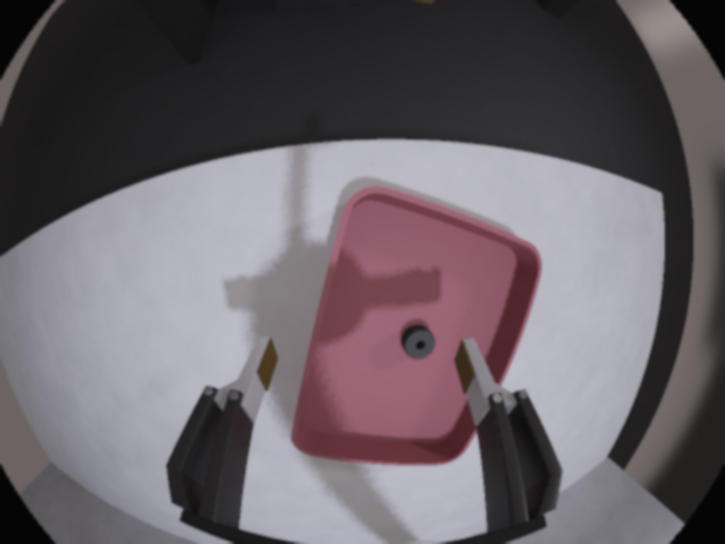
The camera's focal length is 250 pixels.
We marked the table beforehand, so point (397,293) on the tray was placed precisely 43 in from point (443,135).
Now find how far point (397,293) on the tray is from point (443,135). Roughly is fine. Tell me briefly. 43 in, going by the figure you gave.
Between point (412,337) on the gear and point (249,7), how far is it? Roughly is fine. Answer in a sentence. I get 76 in.
